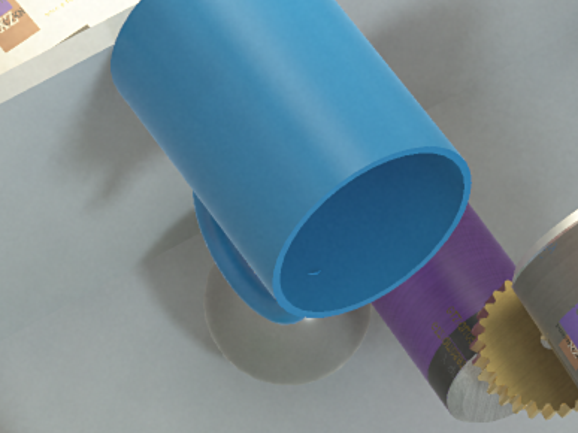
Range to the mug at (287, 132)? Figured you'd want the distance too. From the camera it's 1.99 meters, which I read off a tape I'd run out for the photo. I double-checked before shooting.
1.99 meters

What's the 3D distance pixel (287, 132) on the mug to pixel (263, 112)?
~0.02 meters

